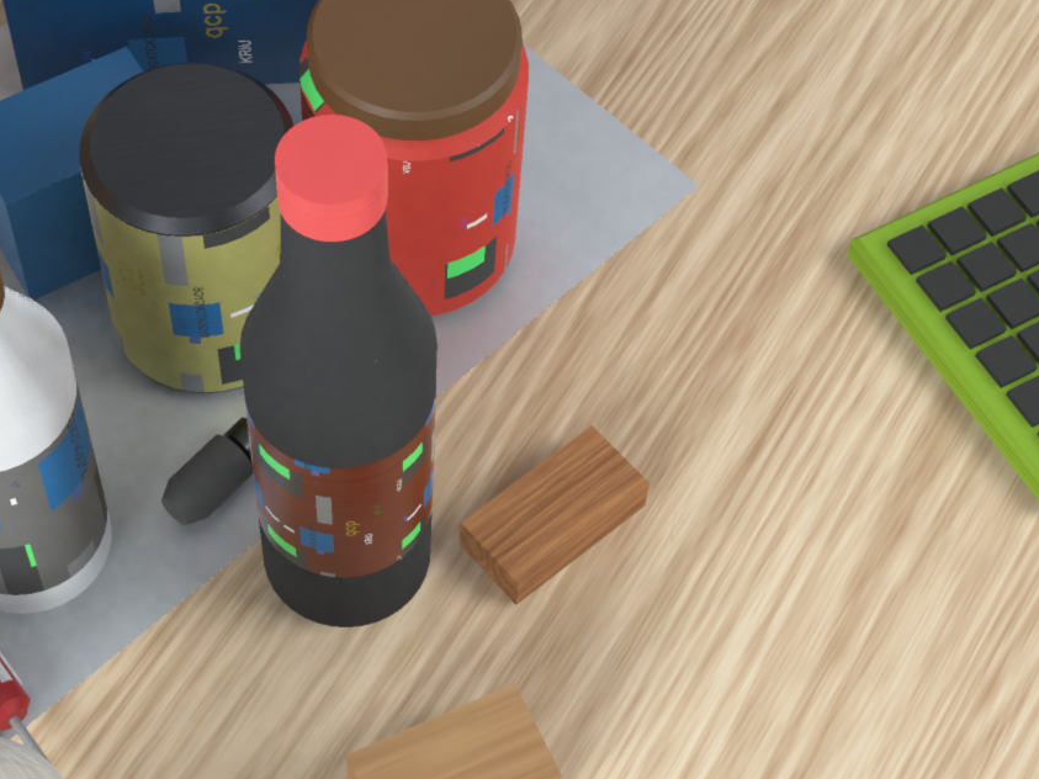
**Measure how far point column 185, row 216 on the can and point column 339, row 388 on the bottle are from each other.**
Roughly 4.5 in

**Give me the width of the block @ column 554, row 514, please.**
Roughly 1.4 in

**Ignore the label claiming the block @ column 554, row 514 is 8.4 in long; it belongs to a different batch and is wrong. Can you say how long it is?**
Roughly 2.6 in

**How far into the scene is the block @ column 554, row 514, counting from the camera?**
Roughly 29.8 in

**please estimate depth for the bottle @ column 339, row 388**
Roughly 24.6 in

